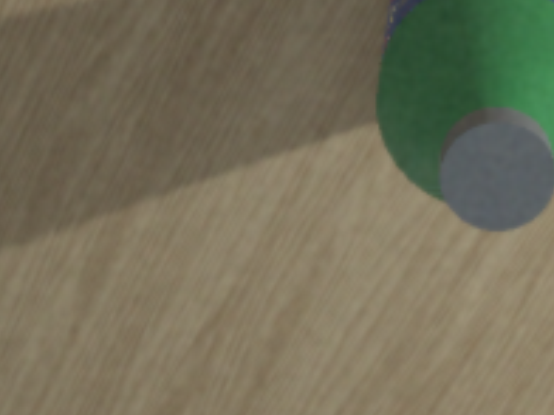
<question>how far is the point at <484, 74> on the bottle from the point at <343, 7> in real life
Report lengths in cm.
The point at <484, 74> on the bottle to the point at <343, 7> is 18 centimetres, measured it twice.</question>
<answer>18 centimetres</answer>
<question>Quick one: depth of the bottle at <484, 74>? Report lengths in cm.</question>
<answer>Approx. 33.8 centimetres</answer>
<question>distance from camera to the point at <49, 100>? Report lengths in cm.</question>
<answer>Approx. 54 centimetres</answer>
